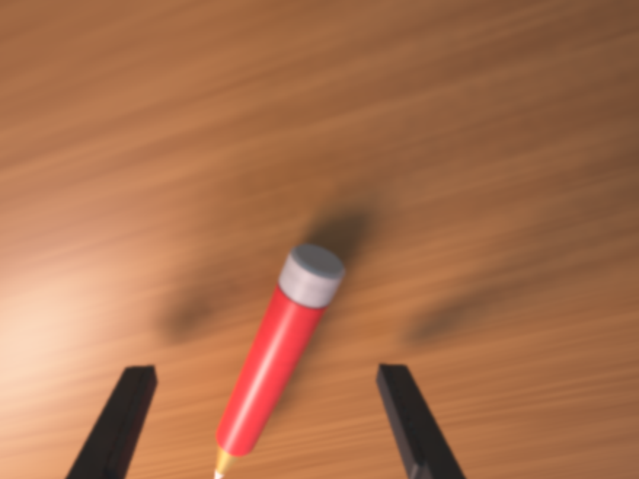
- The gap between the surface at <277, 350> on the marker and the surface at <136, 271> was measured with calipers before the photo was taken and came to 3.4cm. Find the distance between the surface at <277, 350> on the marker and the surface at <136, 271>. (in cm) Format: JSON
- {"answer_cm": 3.4}
